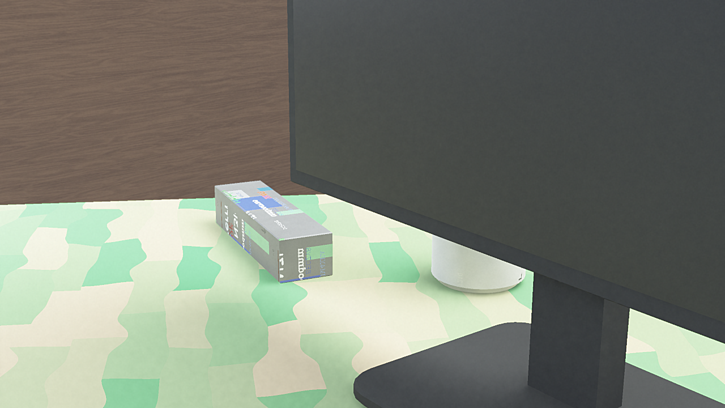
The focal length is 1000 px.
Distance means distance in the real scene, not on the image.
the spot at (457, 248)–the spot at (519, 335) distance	116 mm
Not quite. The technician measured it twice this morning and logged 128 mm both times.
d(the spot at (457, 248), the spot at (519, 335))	128 mm
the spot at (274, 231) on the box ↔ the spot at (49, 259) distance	234 mm
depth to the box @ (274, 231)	935 mm
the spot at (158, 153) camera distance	3718 mm
